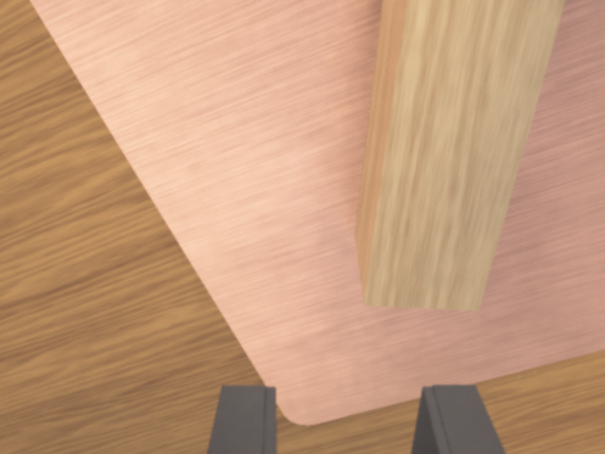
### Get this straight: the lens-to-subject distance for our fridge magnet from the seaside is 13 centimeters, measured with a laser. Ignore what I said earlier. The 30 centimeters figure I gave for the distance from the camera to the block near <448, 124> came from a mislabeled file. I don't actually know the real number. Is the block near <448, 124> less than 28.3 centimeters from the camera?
Yes

